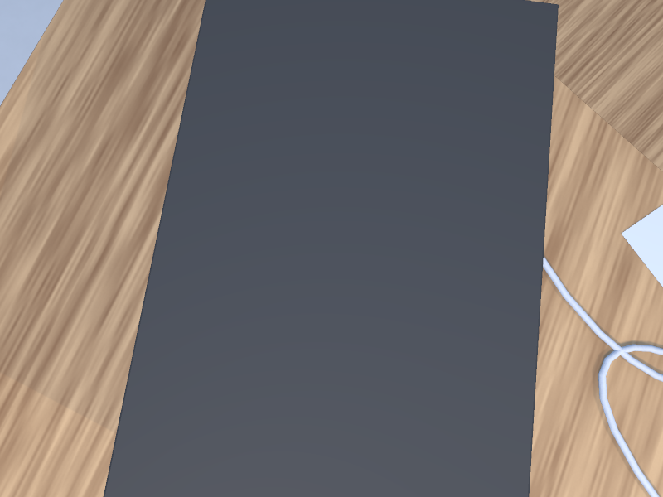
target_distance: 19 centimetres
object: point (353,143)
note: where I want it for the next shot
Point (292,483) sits 16 centimetres from the camera.
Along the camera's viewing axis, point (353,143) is 18.1 centimetres out.
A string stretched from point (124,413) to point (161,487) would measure 2.7 centimetres.
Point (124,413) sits 16.3 centimetres from the camera.
